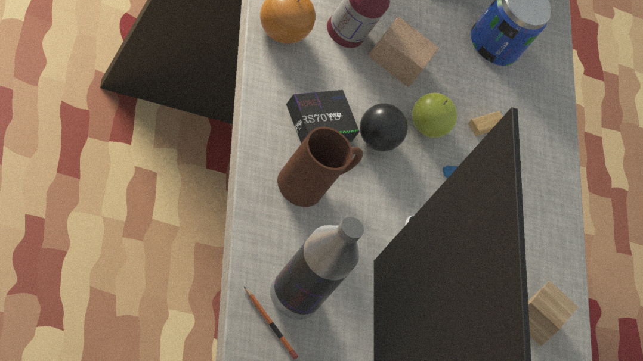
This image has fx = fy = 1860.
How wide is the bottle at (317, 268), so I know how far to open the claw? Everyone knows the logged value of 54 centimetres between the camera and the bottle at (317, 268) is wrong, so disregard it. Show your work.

Distance from the camera ≈ 230.6 cm
Endpoints: (299, 249), (340, 283)
Size in the image = √((340 − 299)² + (283 − 249)²) = 53 px
Actual size = distance from the camera × size in the image / focal length = 230.6 × 53 / 1860 = 6.6 cm
